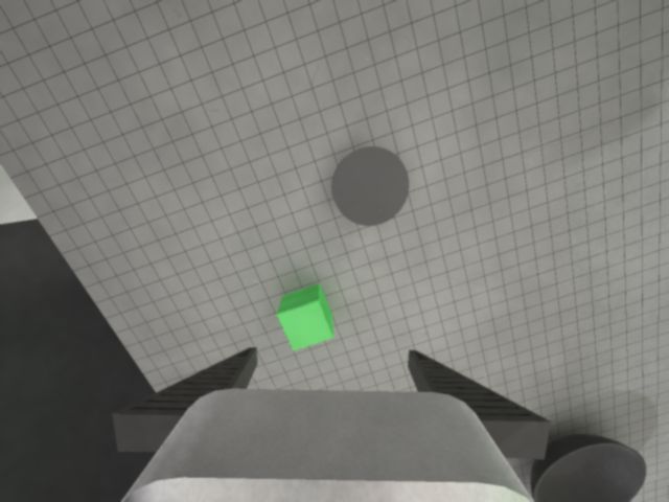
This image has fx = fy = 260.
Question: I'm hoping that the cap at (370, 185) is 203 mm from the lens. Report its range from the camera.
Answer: 174 mm

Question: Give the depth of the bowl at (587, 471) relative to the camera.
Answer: 268 mm

